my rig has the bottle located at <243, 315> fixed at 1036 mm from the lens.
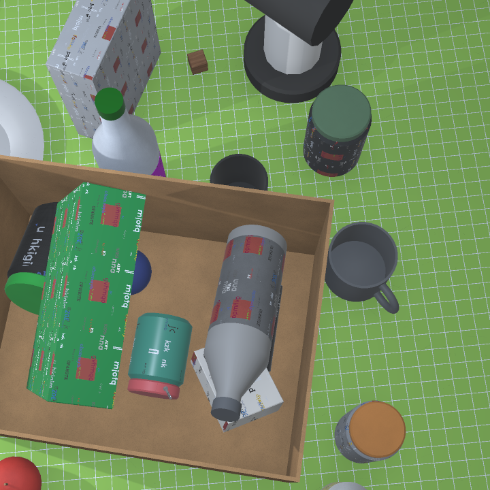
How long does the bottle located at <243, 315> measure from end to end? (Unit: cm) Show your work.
Distance from the camera ≈ 103.6 cm (given)
Endpoints: (223, 421), (262, 226)
Size in the image = sqrt((262 - 223)^2 + (421 - 226)^2) = 199 px
Focal length ≈ 840 px
Actual size = distance from the camera * size in the image / focal length = 103.6 * 199 / 840 = 24.5 cm
